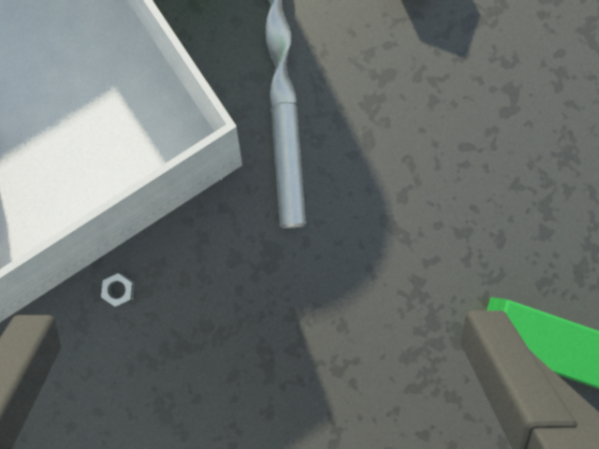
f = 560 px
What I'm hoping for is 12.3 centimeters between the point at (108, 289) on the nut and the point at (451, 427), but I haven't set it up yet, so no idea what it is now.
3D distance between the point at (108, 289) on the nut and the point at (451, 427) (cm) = 17.1
